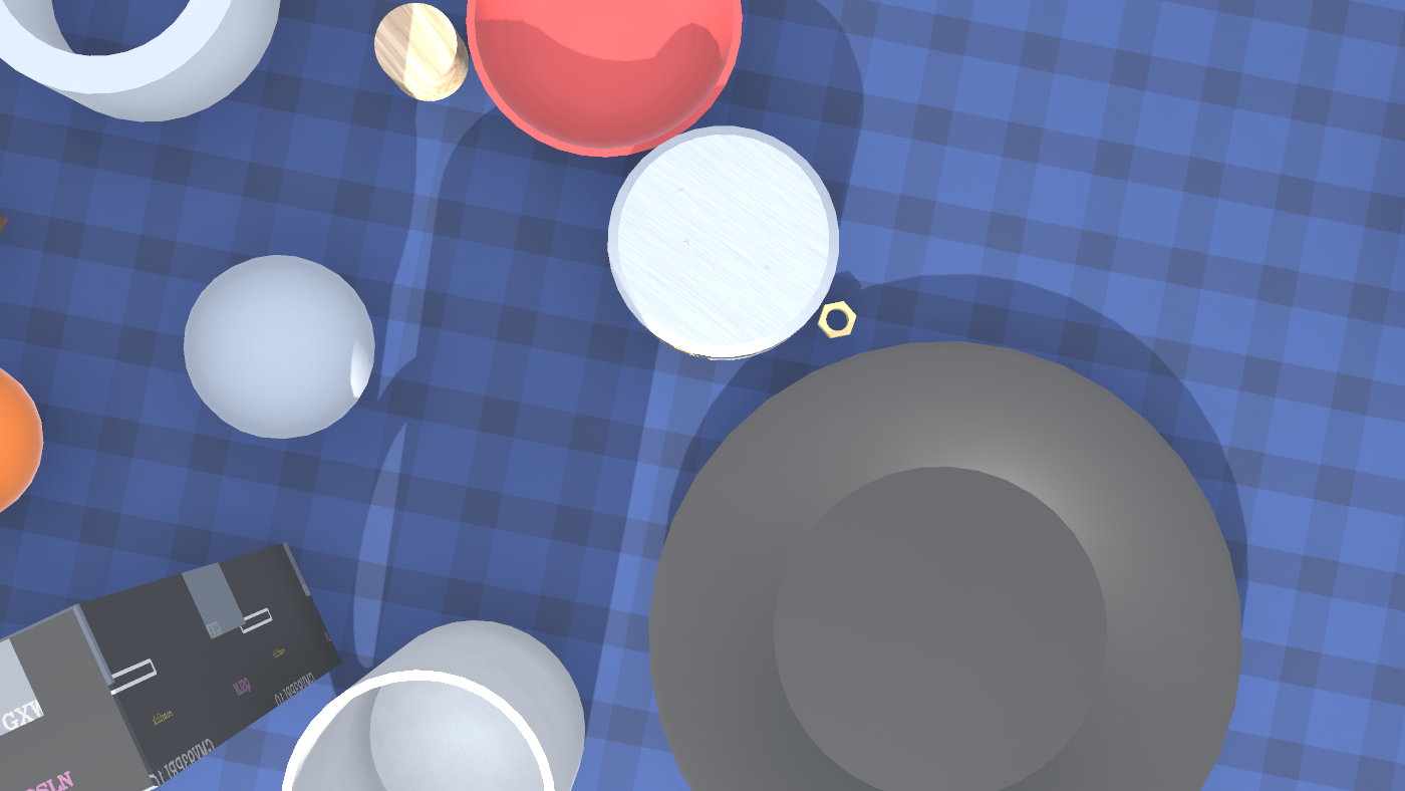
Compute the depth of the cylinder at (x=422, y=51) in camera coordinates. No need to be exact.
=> 0.53 metres
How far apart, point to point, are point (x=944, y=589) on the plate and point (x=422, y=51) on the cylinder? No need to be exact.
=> 0.28 metres
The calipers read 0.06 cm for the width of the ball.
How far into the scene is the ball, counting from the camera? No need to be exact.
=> 0.49 metres
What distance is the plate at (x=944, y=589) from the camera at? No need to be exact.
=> 0.55 metres
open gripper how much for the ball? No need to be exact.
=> That 0.06 cm doesn't fit this picture. I'd estimate 0.06 metres.
